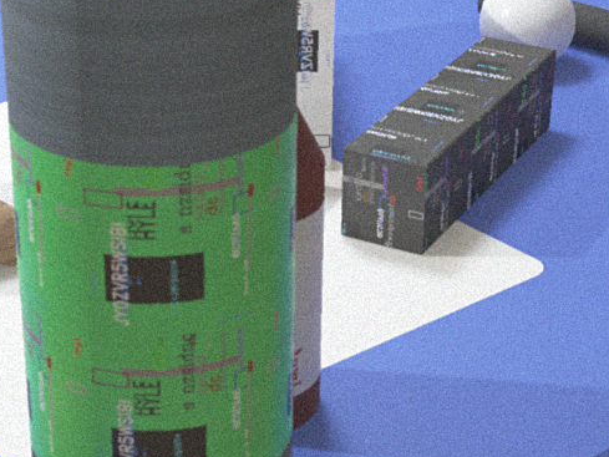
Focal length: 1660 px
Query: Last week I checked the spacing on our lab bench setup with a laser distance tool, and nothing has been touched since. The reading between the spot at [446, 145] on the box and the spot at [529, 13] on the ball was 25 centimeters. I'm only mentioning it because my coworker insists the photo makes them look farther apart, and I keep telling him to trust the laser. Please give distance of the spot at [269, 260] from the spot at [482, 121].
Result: 38 centimeters.
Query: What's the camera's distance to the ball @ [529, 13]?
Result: 114 centimeters.
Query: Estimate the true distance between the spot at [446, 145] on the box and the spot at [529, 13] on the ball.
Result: 25 centimeters.
